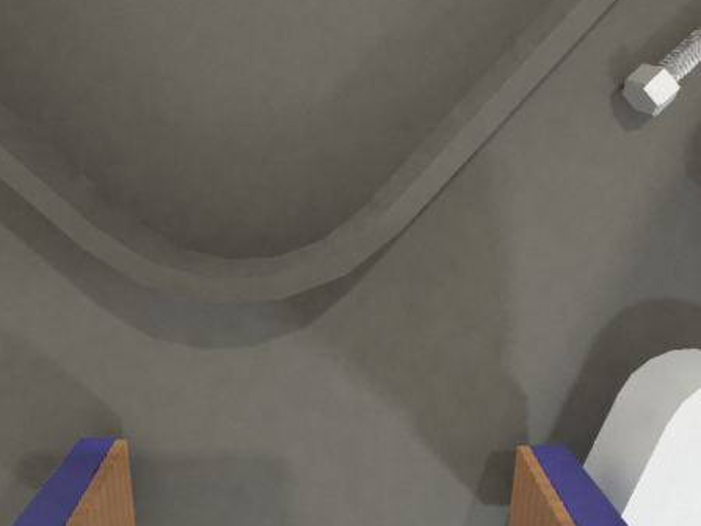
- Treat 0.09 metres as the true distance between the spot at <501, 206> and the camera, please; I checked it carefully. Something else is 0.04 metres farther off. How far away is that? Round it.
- 0.13 metres.
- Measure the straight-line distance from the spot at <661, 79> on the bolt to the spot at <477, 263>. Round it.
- 0.04 metres.
